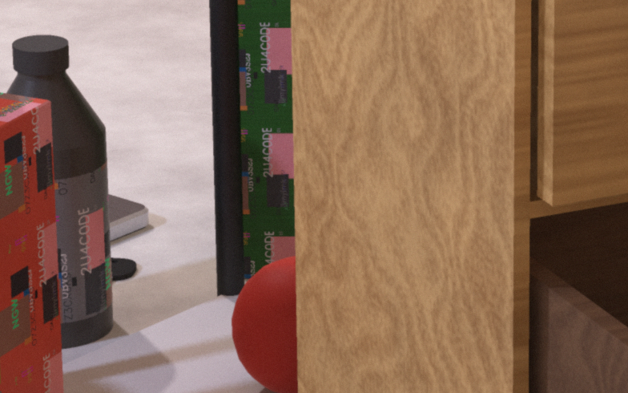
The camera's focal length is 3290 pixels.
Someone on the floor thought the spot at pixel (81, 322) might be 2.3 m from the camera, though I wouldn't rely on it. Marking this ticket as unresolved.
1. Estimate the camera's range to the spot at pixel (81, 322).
1.78 m
